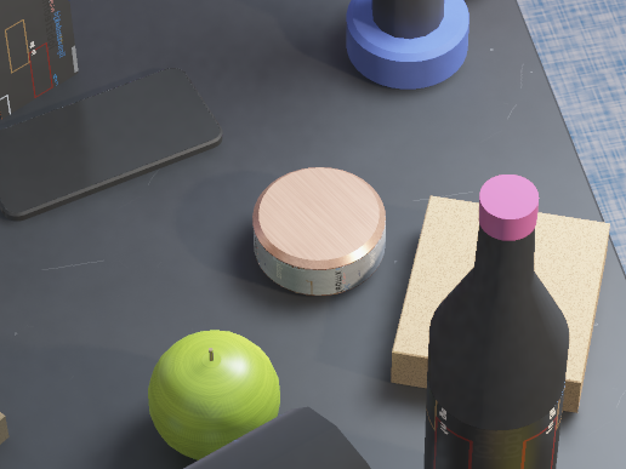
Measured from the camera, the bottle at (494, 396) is 135.3 cm away.
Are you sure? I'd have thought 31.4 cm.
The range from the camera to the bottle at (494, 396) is 135.3 cm.
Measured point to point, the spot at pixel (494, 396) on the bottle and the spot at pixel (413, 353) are 20.7 cm apart.
